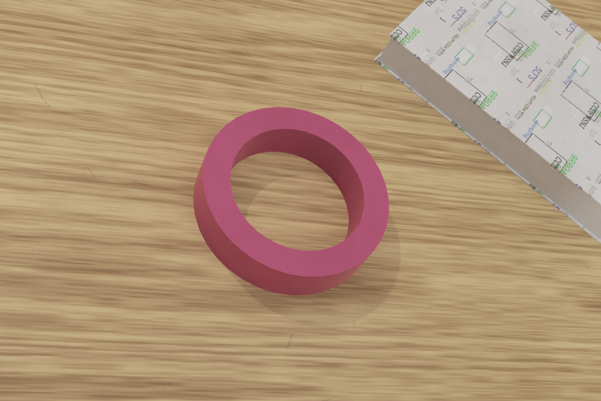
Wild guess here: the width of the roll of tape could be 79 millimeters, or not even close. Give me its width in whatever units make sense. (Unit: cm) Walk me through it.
Depth ~ 45.3 cm
Endpoints: (204, 158), (377, 245)
Apparent size = sqrt((377 - 204)**2 + (245 - 158)**2) = 194 px
Focal length ~ 850 px
Physical size = depth * apparent size / focal length = 45.3 * 194 / 850 = 10.3 cm
